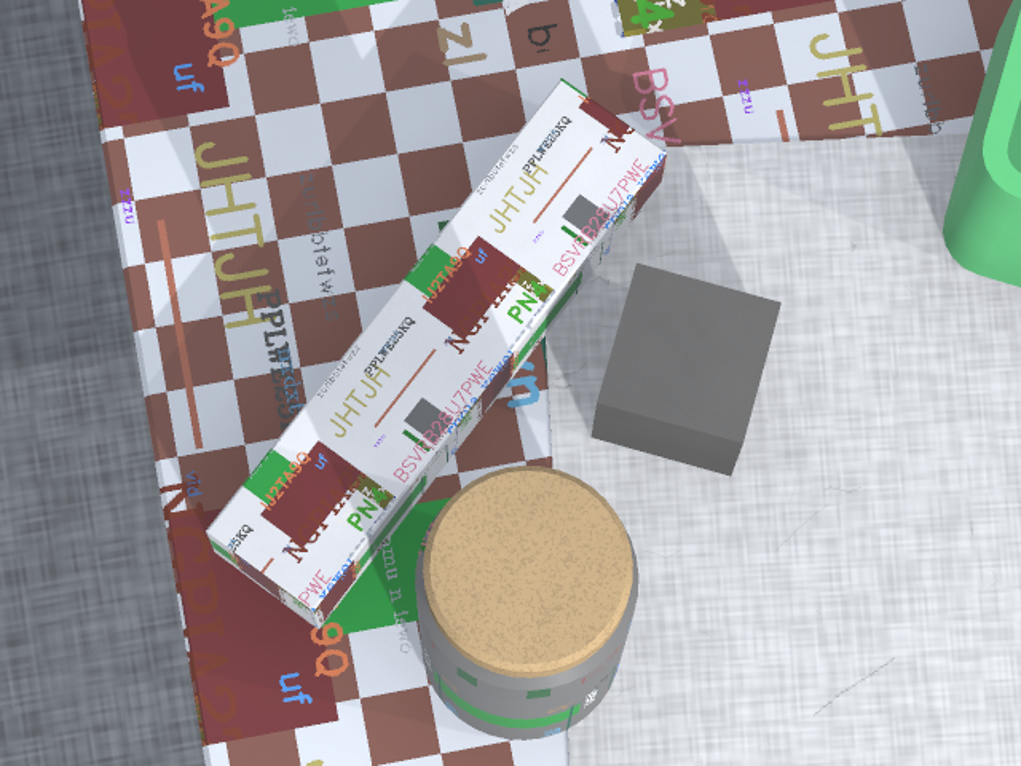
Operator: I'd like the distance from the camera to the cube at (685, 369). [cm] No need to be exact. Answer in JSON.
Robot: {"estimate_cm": 100}
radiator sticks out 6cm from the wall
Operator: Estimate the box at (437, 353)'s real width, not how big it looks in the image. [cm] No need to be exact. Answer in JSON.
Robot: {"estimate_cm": 5}
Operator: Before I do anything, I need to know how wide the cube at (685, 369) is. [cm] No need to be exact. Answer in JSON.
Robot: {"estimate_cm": 5}
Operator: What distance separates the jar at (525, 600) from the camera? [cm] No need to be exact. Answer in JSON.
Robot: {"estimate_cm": 90}
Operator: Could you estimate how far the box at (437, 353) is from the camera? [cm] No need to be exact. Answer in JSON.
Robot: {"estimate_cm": 102}
